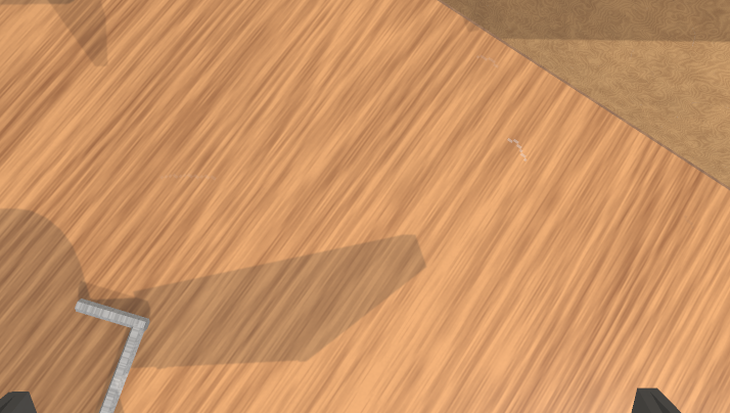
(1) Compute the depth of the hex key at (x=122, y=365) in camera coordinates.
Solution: 14.3 cm
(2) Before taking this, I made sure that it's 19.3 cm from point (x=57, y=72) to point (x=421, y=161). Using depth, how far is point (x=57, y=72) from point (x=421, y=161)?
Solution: 19.3 cm
